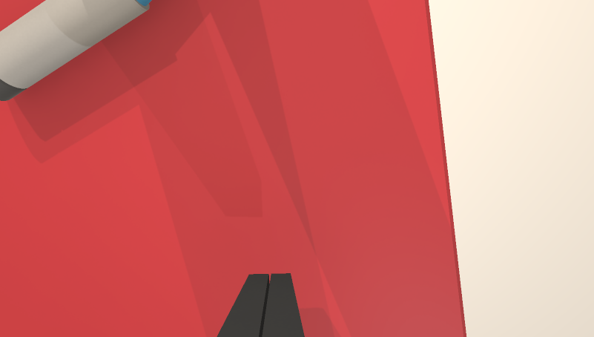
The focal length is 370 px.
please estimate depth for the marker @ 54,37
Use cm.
about 12.1 cm
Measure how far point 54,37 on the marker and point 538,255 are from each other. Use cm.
about 121.3 cm
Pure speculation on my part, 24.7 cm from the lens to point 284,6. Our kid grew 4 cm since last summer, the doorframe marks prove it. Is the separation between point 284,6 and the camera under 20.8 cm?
yep
